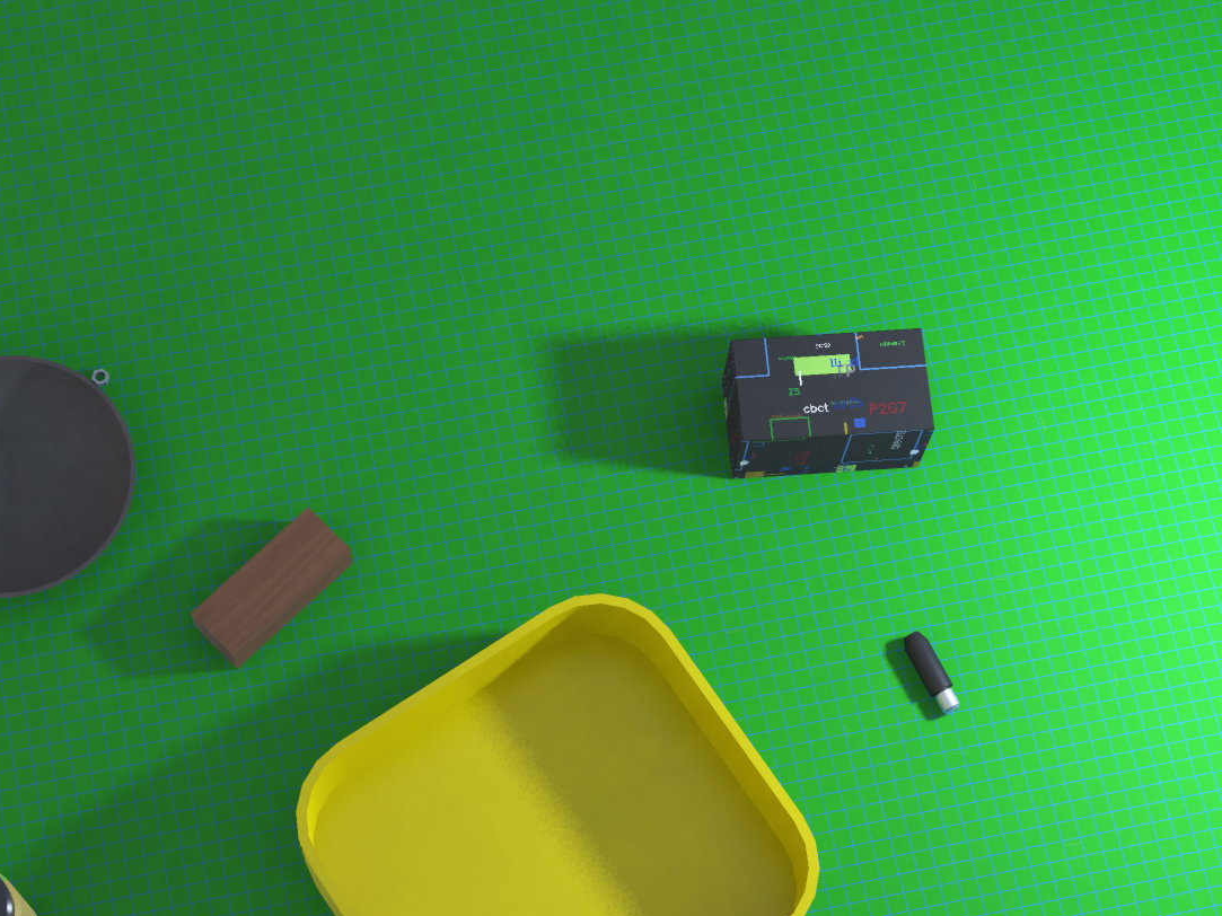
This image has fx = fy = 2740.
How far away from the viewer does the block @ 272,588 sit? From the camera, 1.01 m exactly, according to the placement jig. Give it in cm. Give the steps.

Distance from the camera = 101.0 cm, as given
No estimate is needed, so the answer is 101.0 cm.
